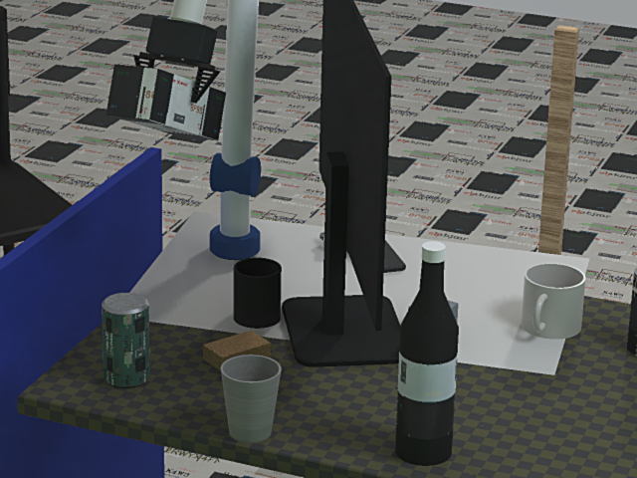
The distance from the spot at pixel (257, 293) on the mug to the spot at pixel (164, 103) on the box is 38 cm.
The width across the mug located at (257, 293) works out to 7 cm.
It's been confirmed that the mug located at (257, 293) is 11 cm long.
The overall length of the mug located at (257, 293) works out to 11 cm.
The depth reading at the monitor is 289 cm.
